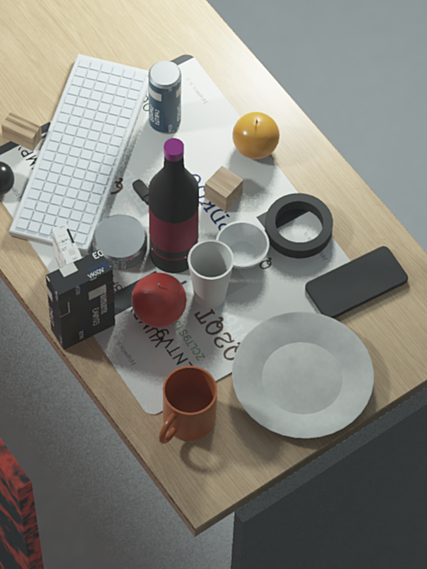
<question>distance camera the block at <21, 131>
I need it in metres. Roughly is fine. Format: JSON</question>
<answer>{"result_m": 3.3}</answer>
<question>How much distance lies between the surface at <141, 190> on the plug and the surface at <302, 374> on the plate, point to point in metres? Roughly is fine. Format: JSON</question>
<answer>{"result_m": 0.4}</answer>
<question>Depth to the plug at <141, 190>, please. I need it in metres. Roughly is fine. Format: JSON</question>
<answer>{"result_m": 3.2}</answer>
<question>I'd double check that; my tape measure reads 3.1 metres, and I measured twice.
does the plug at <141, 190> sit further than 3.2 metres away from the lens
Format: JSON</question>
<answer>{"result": false}</answer>
